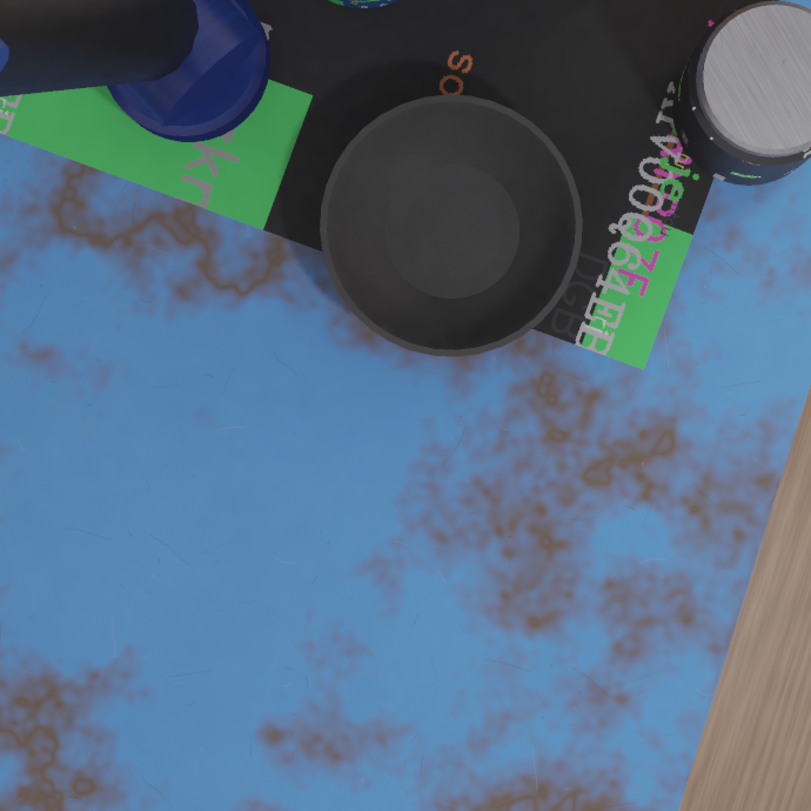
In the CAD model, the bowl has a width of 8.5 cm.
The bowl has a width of 8.5 cm.
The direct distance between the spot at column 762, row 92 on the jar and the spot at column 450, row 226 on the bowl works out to 13.6 cm.
